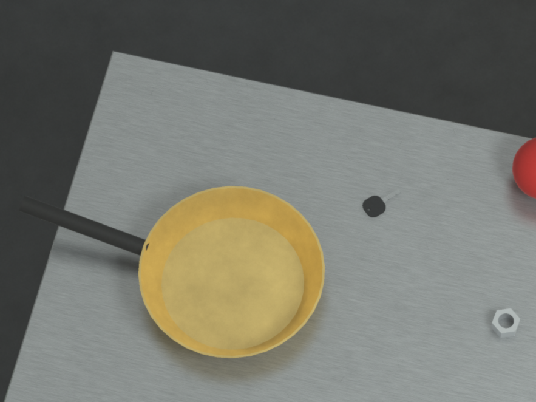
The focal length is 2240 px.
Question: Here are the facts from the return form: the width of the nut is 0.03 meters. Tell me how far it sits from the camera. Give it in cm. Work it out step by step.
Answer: Physical size = 3.0 cm (given)
Opposite edges: (494, 319), (517, 327)
Apparent size = √((517 − 494)² + (327 − 319)²) = 24 px
Distance = focal length × physical size ÷ apparent size = 2240 × 3.0 ÷ 24 = 280.0 cm
